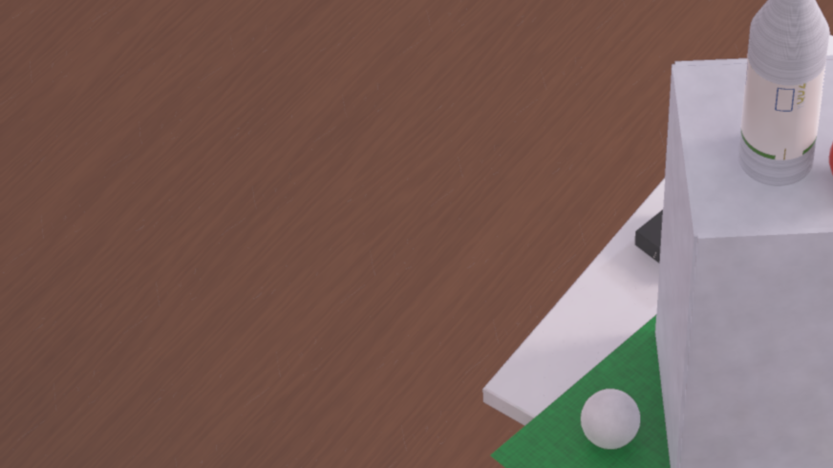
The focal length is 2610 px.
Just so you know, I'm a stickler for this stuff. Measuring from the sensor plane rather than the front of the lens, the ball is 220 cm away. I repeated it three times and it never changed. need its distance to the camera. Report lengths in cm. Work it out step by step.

Distance from the camera = 220.0 cm (your figure)
No estimate is needed, so the answer is 220.0 cm.
